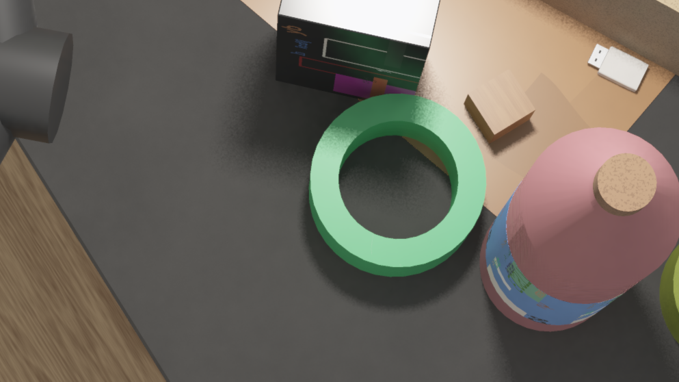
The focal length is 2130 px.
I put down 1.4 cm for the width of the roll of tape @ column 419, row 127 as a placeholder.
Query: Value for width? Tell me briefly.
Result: That'd be about 11.2 cm.
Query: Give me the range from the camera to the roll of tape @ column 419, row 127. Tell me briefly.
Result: Roughly 136.5 cm.
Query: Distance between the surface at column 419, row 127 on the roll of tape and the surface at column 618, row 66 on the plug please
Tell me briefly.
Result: I get 14.6 cm.
